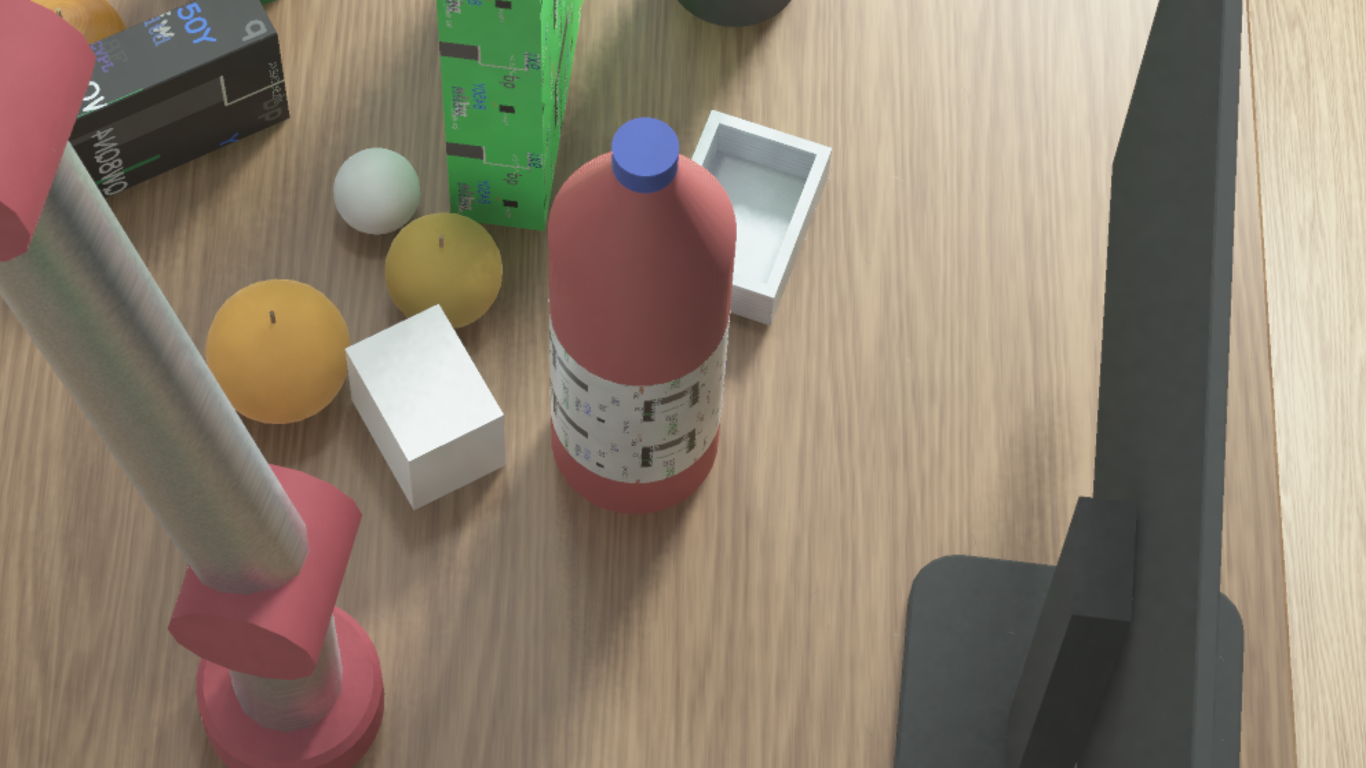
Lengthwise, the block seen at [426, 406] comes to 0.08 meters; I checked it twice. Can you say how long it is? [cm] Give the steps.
True size = 8.0 cm (from the question)
There's nothing to calculate: the length is 8.0 cm.
